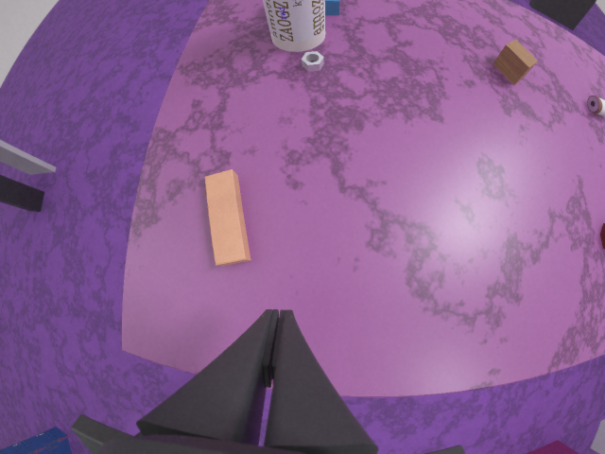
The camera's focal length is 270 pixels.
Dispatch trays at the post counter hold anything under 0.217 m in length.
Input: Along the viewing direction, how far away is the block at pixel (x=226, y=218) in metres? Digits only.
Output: 0.198
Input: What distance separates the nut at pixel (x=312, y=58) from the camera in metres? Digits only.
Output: 0.235
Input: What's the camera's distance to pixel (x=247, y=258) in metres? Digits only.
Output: 0.197
